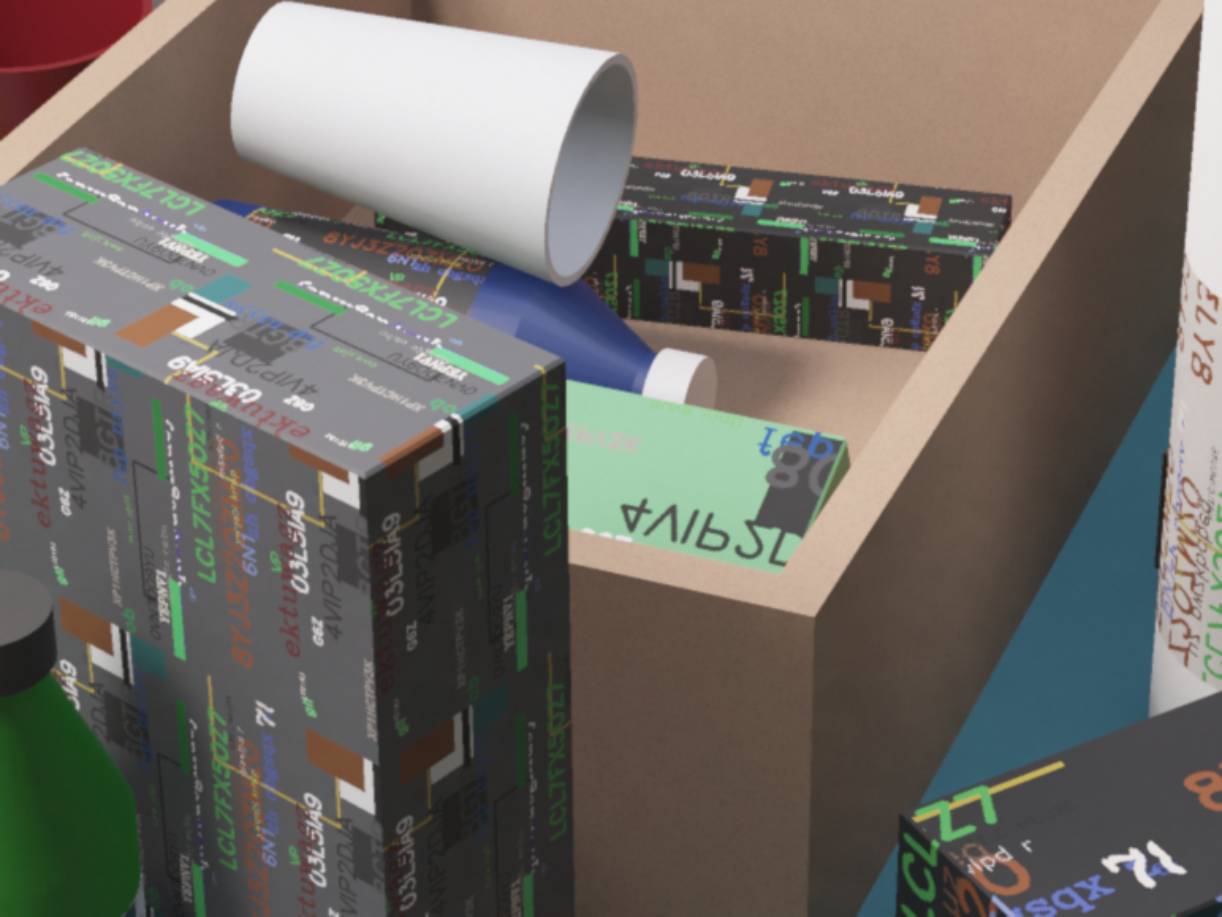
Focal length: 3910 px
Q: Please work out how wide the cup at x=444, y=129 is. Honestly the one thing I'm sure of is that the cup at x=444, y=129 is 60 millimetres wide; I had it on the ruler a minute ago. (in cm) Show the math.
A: Actual size ≈ 6.0 cm (from the question)
There's nothing to calculate: the width is 6.0 cm.
